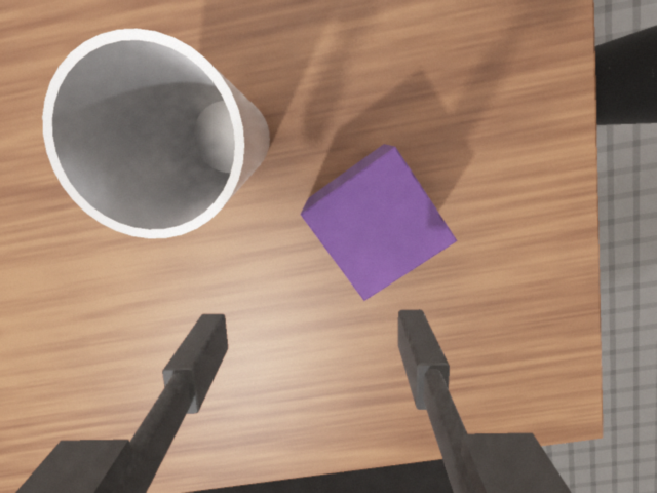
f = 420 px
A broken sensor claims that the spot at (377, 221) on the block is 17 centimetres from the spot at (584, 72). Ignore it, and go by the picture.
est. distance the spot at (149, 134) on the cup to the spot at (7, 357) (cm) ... 21.1
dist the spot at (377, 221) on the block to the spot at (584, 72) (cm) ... 15
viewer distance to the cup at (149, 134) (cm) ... 19.9
